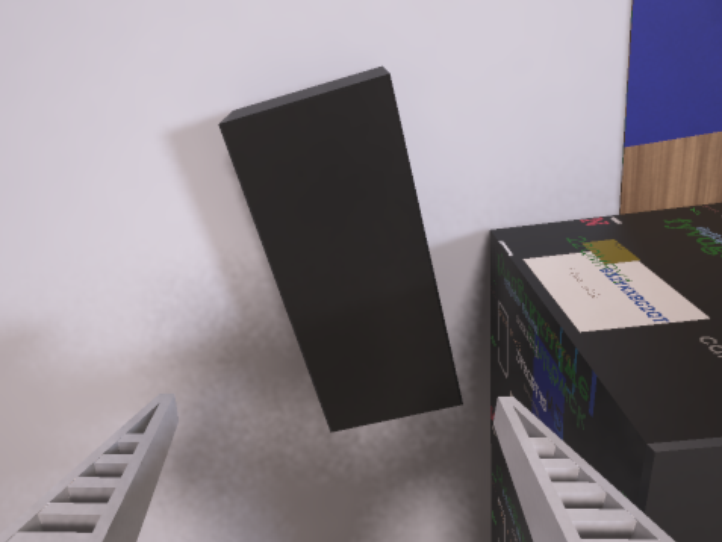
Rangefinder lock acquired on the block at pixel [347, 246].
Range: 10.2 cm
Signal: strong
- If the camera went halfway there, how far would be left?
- 5.1 cm
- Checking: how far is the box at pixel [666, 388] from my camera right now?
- 6.8 cm
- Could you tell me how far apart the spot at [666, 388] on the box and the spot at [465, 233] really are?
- 5.9 cm
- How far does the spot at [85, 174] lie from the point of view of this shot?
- 11 cm
